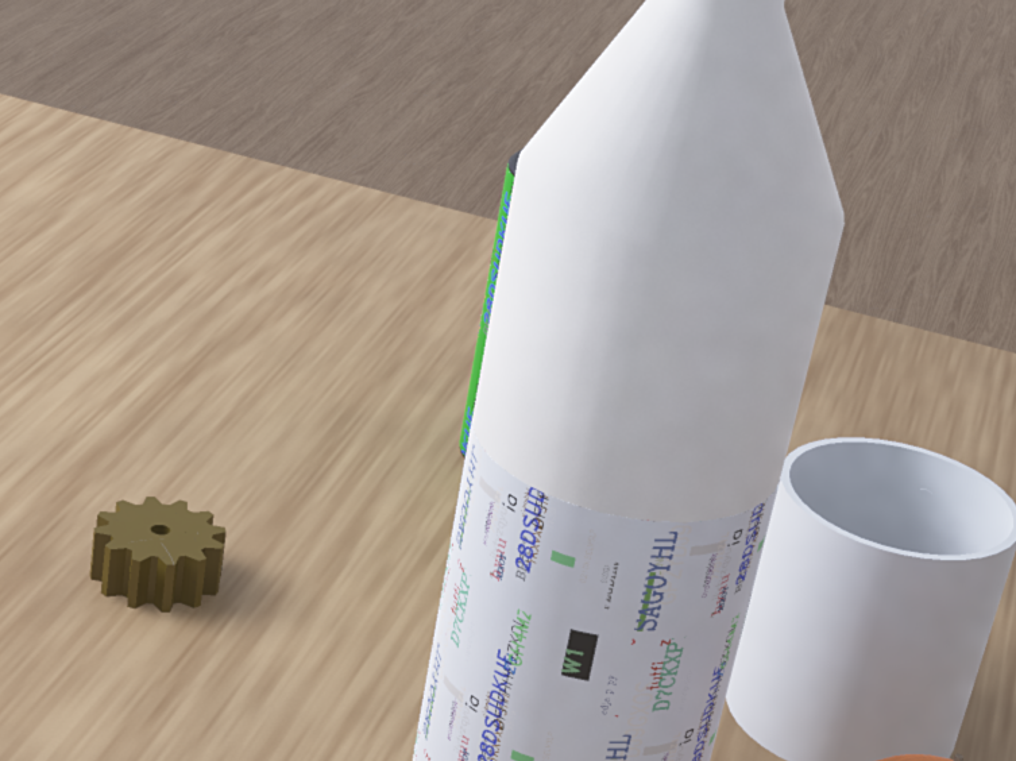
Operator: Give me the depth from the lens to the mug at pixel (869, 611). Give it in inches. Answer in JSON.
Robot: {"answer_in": 30.3}
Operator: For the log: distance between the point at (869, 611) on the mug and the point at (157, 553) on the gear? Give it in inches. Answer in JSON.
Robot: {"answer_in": 9.8}
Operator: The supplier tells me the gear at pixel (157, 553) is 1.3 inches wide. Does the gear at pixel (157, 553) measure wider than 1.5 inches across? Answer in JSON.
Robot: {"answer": false}
